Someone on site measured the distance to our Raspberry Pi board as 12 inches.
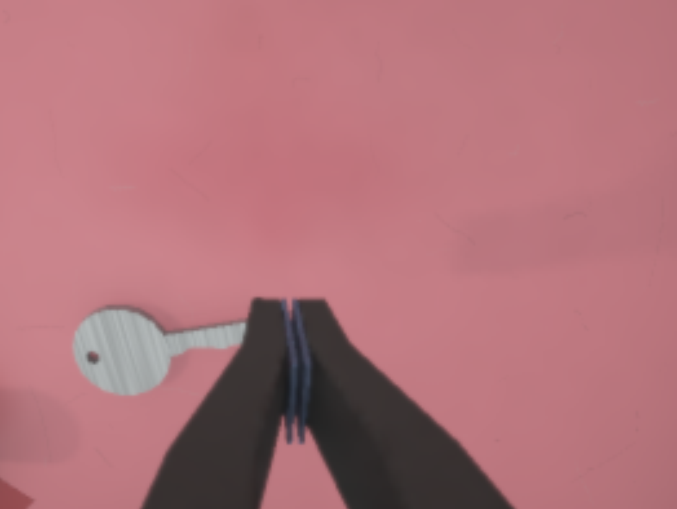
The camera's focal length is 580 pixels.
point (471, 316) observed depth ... 6.5 inches
